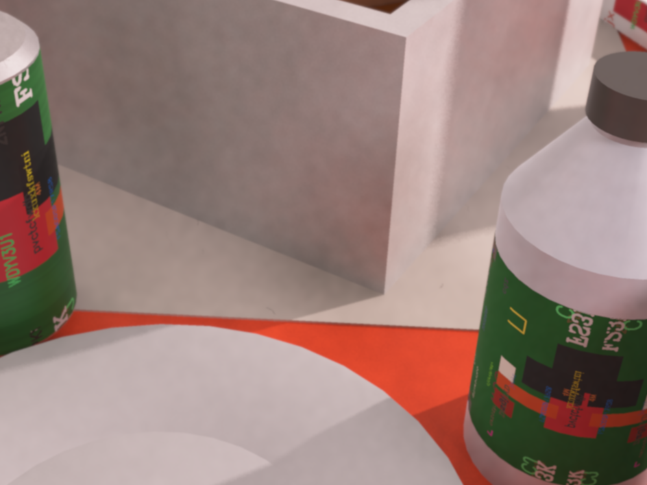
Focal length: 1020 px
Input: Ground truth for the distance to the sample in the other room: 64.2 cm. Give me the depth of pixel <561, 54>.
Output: The z-distance from the camera to pixel <561, 54> is 55.5 cm.
